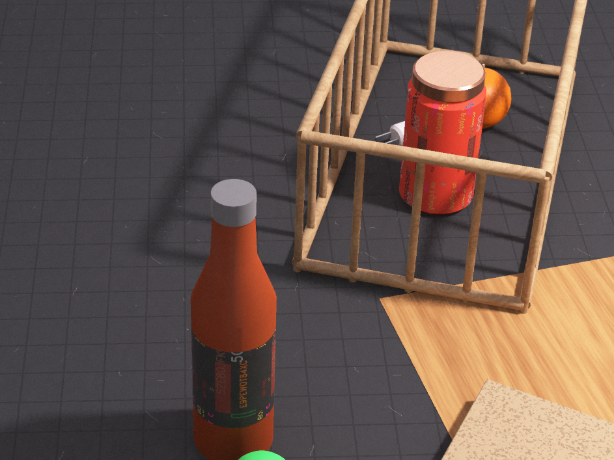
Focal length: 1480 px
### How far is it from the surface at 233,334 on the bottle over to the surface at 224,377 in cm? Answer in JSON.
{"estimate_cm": 4.2}

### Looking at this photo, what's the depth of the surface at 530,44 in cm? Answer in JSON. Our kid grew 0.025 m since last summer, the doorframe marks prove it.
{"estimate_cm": 157.1}

